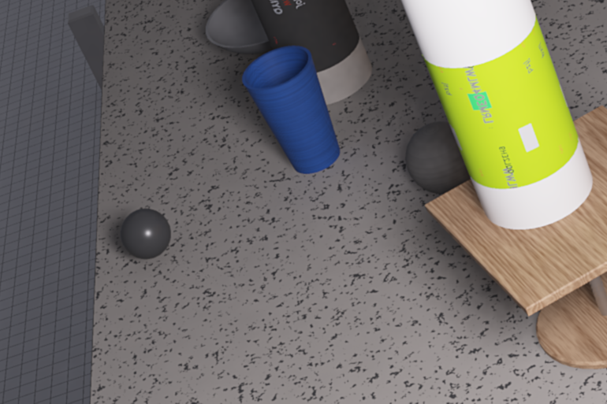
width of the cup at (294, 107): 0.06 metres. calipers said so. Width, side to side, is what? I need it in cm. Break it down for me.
Actual span: about 6.0 cm (given)
Answer: 6.0 cm
